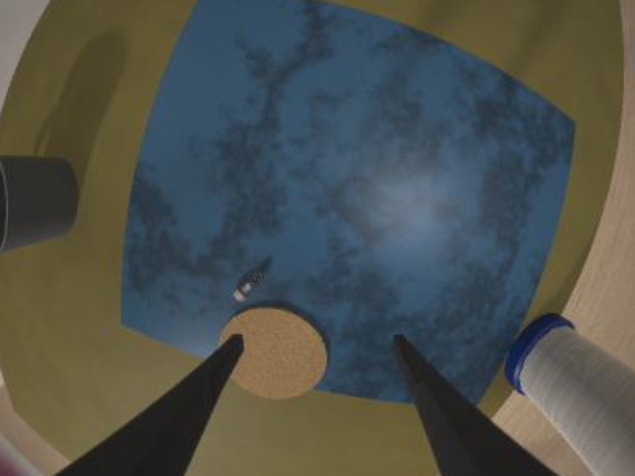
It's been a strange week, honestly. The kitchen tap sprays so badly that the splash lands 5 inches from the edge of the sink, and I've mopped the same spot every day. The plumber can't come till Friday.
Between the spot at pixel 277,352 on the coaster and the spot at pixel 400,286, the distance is 4 inches.
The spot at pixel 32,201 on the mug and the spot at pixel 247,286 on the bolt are 7 inches apart.
